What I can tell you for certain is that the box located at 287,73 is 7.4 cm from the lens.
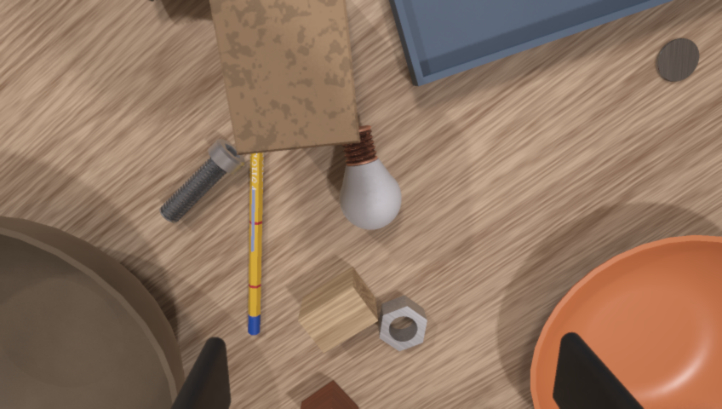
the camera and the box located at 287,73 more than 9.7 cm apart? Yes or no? No.
